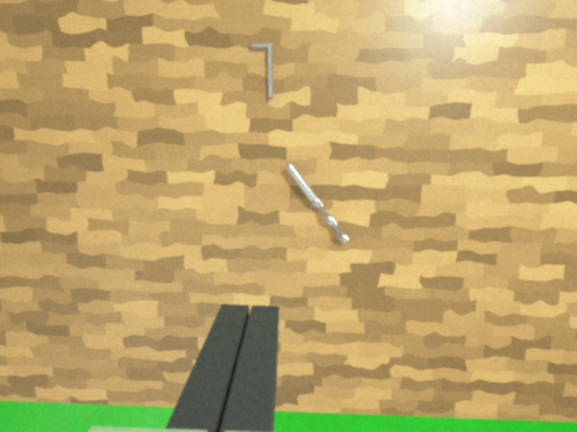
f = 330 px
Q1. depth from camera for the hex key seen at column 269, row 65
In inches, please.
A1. 12 inches

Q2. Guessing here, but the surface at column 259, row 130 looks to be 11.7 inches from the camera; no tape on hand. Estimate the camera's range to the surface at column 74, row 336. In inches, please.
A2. 14.3 inches

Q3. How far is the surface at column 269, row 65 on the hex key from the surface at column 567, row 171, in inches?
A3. 12 inches

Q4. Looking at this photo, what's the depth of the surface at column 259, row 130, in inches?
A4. 12.6 inches

